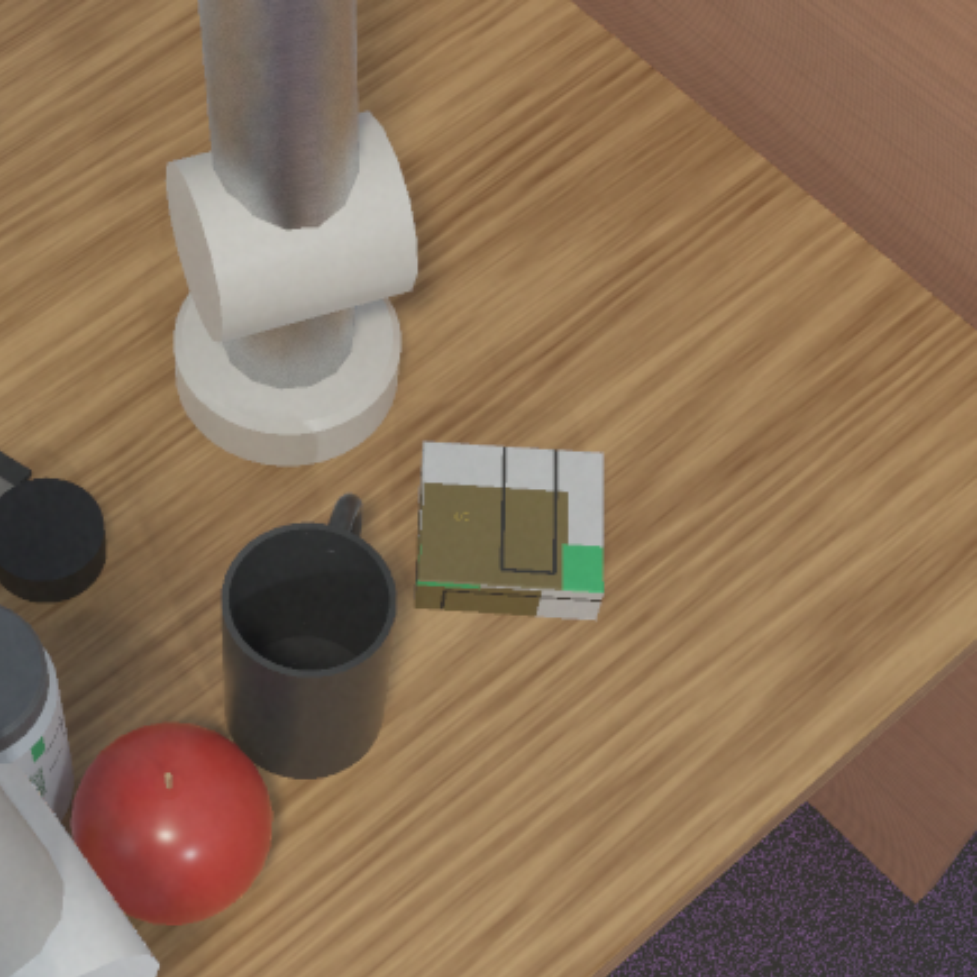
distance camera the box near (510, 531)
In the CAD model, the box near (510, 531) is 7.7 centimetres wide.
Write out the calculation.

Physical span: about 7.7 cm (given)
Edges: (419, 524), (603, 536)
Span in pixels = sqrt((603 - 419)^2 + (536 - 524)^2) = 184 px
Focal length: about 2200 px
Distance = focal length * physical span / span in pixels = 2200 * 7.7 / 184 = 92.1 cm
